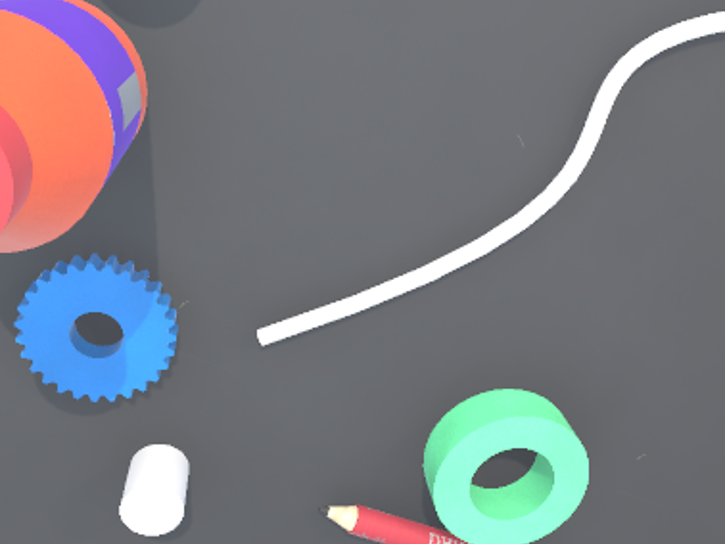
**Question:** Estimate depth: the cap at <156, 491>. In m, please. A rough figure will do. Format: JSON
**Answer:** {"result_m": 0.26}

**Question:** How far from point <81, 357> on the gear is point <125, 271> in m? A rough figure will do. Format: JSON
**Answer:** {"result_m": 0.03}

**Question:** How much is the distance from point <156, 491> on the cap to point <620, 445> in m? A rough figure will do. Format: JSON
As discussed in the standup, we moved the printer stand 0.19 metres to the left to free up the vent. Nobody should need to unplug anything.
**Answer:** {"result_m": 0.18}

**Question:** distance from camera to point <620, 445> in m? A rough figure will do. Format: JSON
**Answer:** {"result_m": 0.3}

